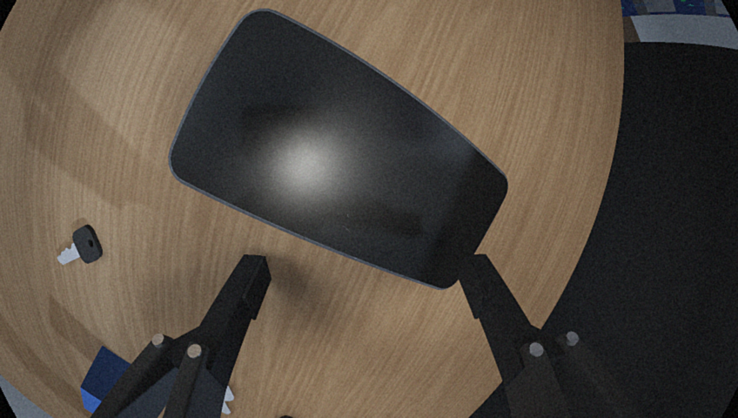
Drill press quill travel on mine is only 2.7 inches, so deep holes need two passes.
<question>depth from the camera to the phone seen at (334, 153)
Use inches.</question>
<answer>In camera coordinates, the phone seen at (334, 153) has a depth of 3.7 inches.</answer>
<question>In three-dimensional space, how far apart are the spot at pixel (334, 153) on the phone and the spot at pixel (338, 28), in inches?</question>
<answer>The spot at pixel (334, 153) on the phone and the spot at pixel (338, 28) are 2.1 inches apart.</answer>
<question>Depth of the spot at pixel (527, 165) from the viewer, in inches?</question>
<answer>The camera depth at the spot at pixel (527, 165) is 5.6 inches.</answer>
